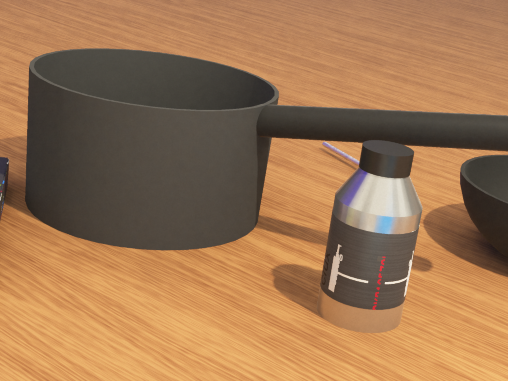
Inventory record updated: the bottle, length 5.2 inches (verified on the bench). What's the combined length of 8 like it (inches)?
41.6
